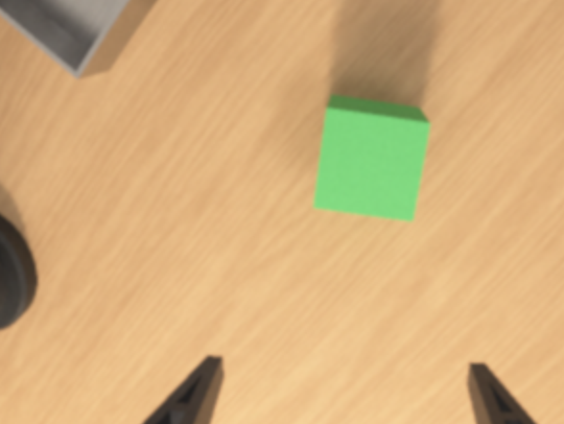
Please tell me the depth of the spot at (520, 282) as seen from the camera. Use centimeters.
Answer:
Around 36.8 cm.
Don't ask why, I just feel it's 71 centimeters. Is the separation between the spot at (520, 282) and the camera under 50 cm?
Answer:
Yep
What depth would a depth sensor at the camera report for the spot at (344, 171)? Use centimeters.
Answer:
Estimated at 30.5 cm.
